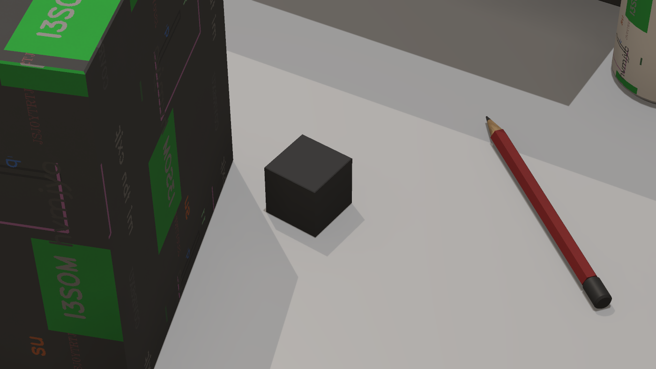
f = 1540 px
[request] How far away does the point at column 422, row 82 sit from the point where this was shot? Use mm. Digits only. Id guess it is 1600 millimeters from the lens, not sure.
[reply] 863
